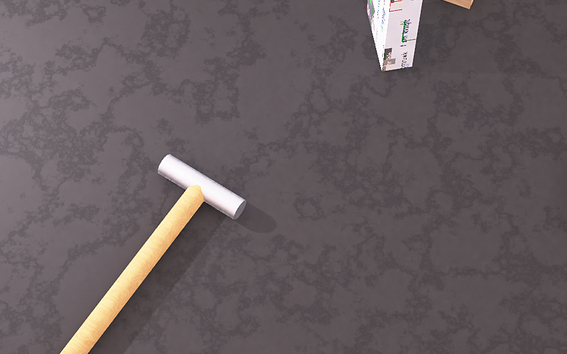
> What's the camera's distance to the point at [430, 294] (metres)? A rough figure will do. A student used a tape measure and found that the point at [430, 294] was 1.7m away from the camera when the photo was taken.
1.7
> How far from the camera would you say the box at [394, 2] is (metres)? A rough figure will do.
1.7
